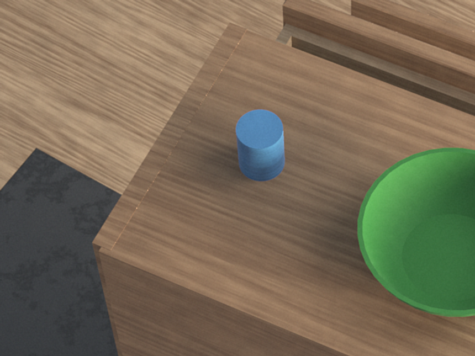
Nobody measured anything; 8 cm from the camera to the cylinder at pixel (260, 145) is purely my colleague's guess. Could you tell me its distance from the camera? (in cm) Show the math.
Actual size ≈ 2.8 cm
Edges: (237, 146), (283, 144)
Apparent size = sqrt((283 - 237)^2 + (146 - 144)^2) = 46 px
Focal length ≈ 1840 px
Distance from the camera = focal length * actual size / apparent size = 1840 * 2.8 / 46 = 112.0 cm
